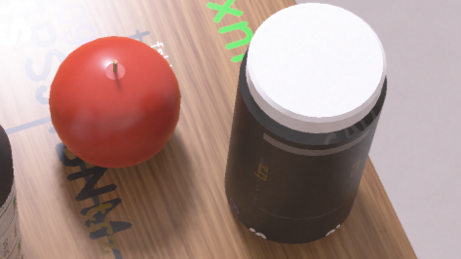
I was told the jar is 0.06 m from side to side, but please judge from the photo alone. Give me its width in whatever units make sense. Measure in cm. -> 7.3 cm
